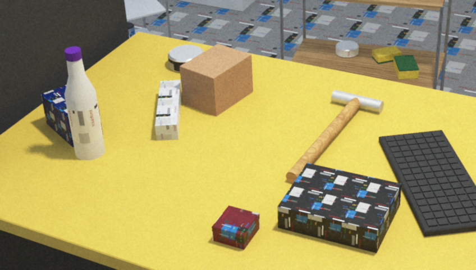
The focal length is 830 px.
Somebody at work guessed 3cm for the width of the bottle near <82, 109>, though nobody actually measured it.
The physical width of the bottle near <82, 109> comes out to 6cm.
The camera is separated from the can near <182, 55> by 195cm.
